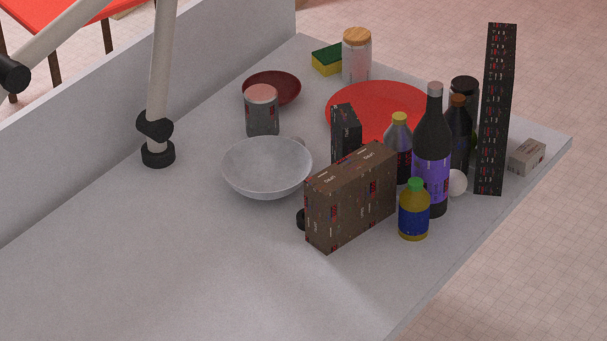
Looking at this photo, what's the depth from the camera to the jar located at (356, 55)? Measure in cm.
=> 263 cm.
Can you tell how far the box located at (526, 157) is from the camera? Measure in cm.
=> 240 cm.
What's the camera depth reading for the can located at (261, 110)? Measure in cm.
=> 247 cm.
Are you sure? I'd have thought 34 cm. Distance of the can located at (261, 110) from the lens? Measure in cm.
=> 247 cm.
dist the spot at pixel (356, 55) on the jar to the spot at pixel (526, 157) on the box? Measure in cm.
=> 47 cm.
